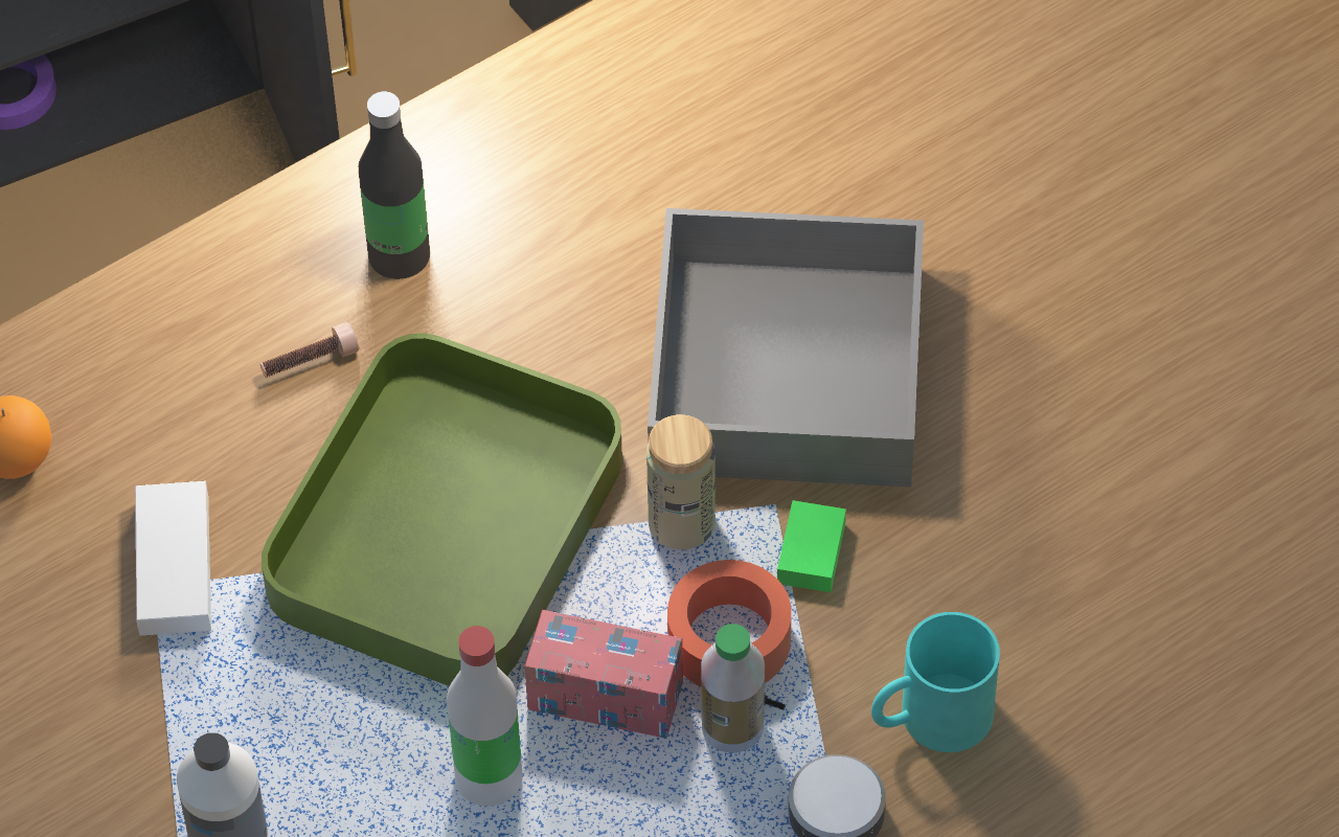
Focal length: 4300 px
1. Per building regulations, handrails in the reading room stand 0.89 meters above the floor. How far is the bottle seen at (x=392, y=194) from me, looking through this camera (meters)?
~4.02 meters.
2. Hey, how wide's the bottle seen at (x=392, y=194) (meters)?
~0.06 meters.
